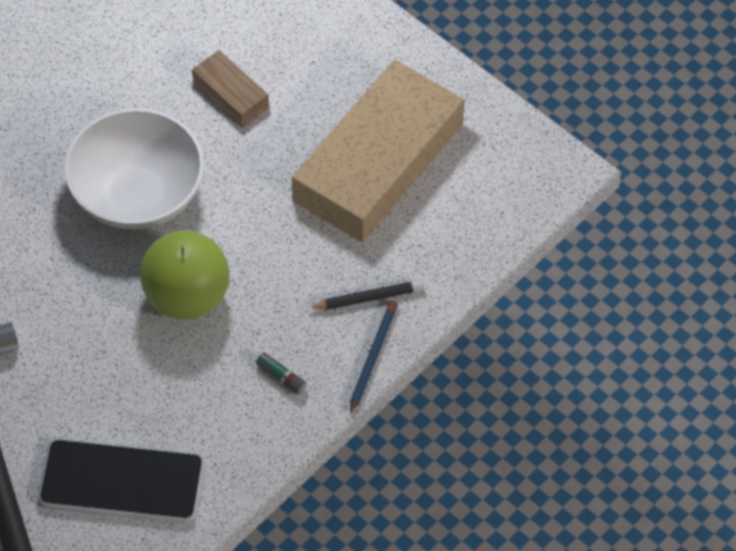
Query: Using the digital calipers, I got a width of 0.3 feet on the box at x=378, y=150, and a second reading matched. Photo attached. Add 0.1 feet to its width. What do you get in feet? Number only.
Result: 0.4
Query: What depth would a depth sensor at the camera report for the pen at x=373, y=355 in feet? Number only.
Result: 8.4
